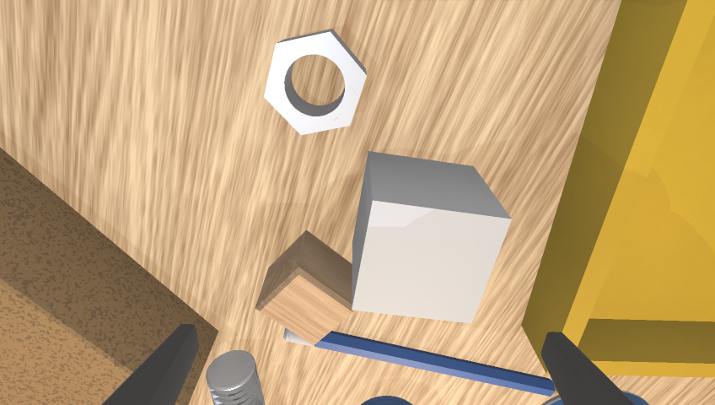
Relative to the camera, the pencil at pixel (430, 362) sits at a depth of 0.169 meters.
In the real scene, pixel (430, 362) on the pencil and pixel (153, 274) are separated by 0.12 meters, point to point.
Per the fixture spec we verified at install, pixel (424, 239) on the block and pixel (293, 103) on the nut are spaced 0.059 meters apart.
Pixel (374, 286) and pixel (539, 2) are 0.103 meters apart.
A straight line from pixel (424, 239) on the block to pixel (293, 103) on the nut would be 0.059 meters long.
